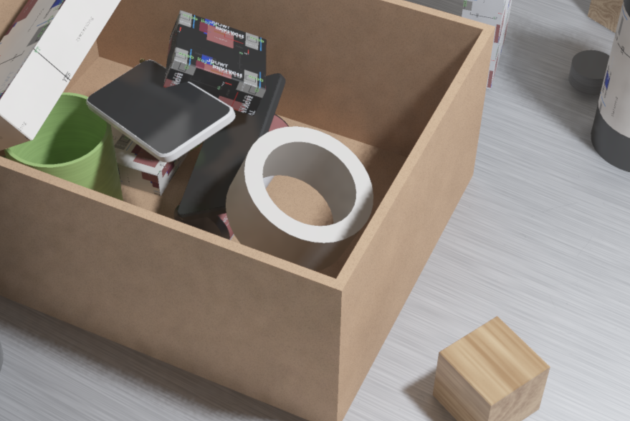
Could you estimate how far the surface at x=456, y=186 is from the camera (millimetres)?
Its depth is about 1030 mm.
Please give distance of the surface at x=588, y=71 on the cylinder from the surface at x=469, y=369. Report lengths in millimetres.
Just about 405 mm.
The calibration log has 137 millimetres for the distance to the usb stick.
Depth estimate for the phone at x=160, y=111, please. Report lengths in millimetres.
The camera is 935 mm from the phone at x=160, y=111.
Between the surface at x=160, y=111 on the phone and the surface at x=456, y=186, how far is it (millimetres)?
Around 267 mm.
